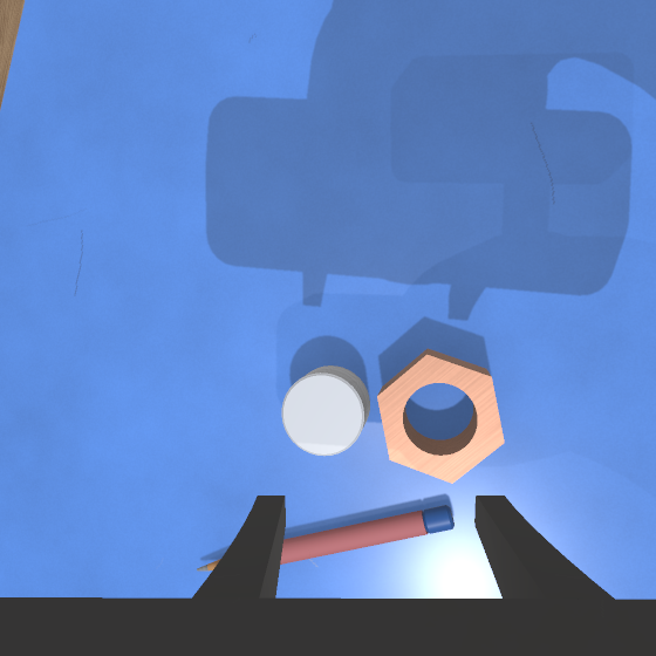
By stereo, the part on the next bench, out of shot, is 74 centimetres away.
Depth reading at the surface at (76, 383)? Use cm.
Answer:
It's roughly 24.2 cm from the lens.
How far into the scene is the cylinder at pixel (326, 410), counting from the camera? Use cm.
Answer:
That's 20.3 cm.
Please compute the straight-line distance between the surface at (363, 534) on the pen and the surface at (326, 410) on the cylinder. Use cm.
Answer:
They're about 5.1 cm apart.
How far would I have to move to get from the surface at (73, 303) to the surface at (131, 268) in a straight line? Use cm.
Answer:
They're about 3 cm apart.
